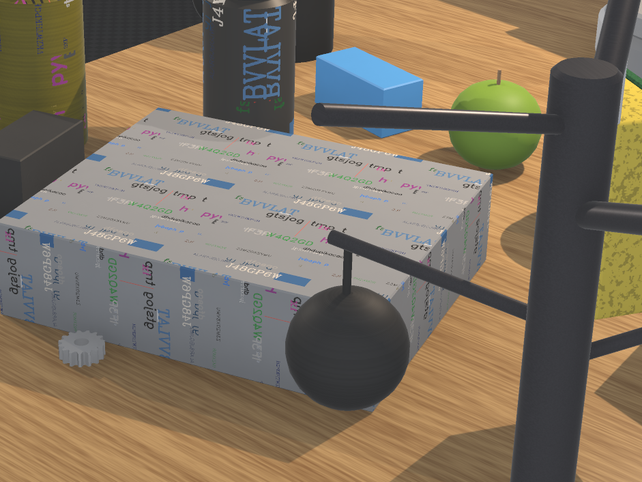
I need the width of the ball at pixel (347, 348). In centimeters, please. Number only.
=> 4.9
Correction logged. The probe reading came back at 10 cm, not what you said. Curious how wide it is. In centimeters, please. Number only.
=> 10
